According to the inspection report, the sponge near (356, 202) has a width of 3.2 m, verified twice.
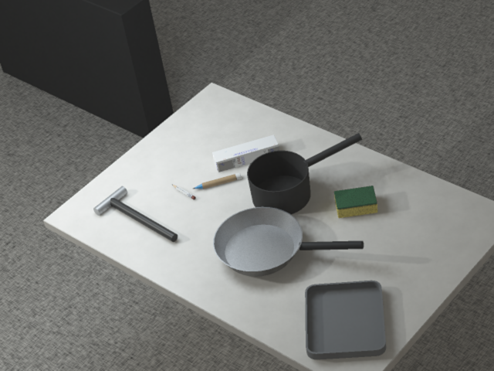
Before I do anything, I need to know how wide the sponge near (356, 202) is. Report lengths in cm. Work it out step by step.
3.2 m can't be right, so I'll go by the picture.
Depth ≈ 324.1 cm
Opposite edges: (354, 188), (358, 214)
Span in pixels = sqrt((358 - 354)^2 + (214 - 188)^2) = 26 px
Focal length ≈ 1190 px
True span = depth * span in pixels / focal length = 324.1 * 26 / 1190 = 7.1 cm
